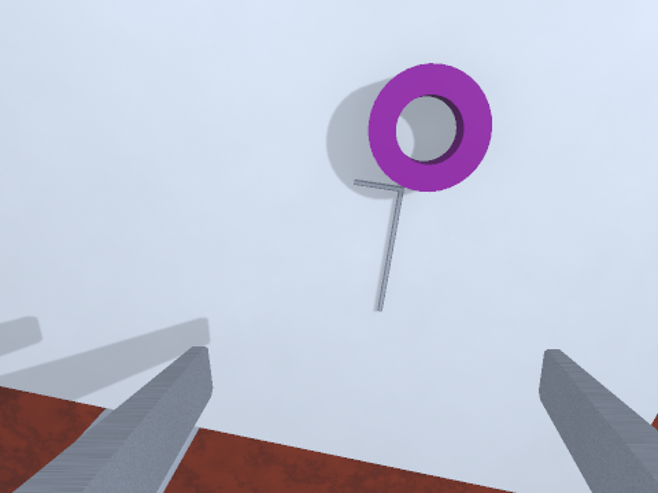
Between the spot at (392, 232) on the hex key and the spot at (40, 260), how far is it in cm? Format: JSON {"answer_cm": 20}
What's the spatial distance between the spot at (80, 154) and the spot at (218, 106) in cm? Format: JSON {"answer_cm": 8}
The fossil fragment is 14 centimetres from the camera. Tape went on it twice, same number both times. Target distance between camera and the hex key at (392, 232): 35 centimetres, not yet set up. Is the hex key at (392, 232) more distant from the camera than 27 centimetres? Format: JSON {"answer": false}
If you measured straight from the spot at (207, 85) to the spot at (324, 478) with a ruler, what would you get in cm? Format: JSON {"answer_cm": 114}
